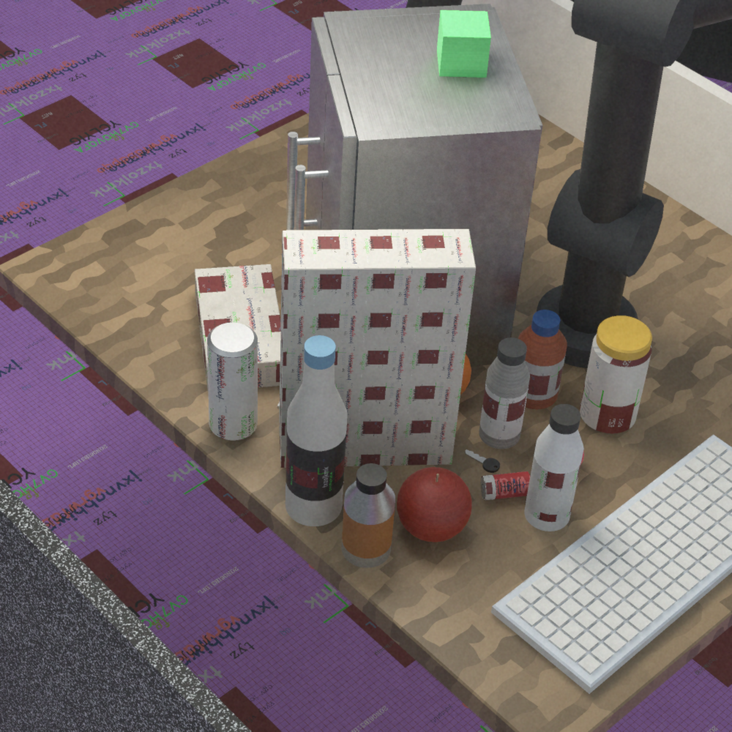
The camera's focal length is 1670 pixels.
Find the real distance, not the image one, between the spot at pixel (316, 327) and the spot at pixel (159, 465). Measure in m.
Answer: 1.02
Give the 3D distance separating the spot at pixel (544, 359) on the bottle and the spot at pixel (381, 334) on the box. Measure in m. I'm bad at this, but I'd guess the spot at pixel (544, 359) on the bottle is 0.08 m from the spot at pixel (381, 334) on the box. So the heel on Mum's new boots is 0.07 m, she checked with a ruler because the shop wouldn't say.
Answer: 0.24
